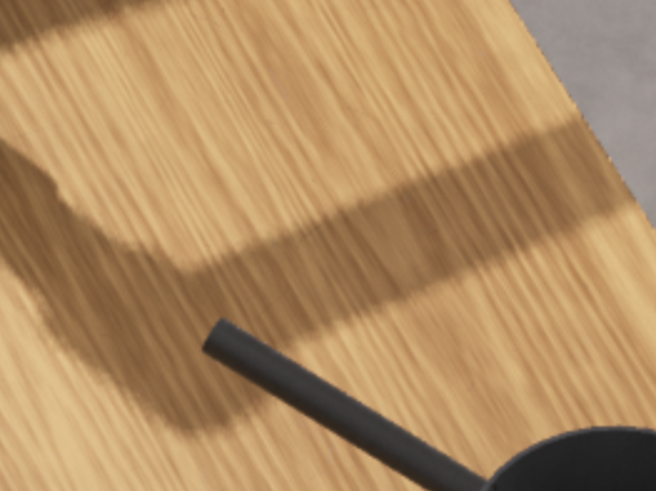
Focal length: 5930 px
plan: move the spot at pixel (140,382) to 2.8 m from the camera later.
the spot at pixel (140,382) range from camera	3.3 m
